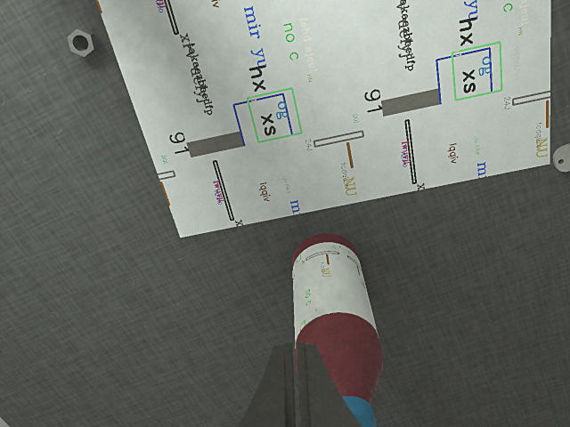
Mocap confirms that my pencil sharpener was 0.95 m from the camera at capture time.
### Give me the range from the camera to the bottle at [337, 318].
Around 0.333 m.

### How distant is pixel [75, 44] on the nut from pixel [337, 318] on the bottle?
Around 0.254 m.

